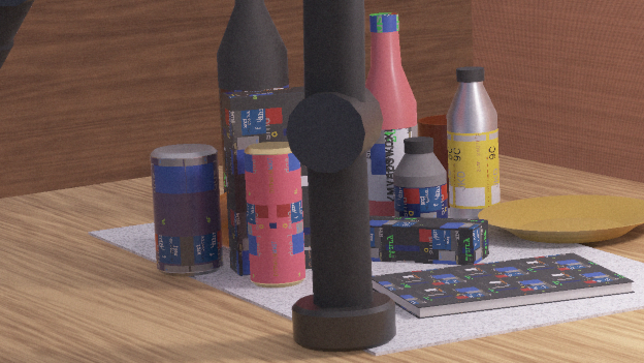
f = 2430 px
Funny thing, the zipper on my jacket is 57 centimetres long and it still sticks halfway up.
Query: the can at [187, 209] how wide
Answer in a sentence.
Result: The can at [187, 209] measures 6 centimetres across.
